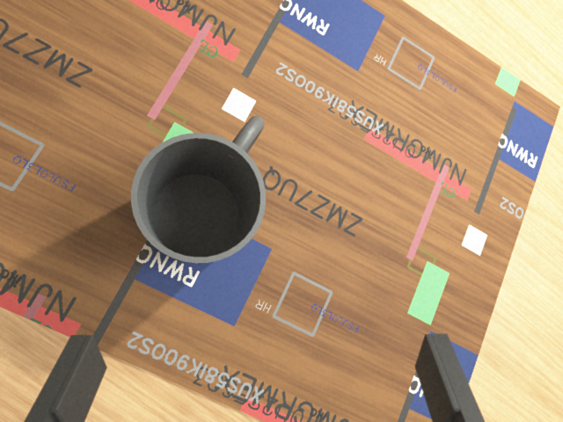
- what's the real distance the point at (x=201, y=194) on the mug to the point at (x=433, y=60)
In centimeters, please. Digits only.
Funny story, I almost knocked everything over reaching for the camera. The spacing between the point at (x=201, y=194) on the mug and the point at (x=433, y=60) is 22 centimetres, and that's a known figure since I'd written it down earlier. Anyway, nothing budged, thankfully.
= 22
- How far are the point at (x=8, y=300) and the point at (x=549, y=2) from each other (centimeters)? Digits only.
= 49.6
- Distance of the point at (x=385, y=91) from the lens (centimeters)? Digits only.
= 30
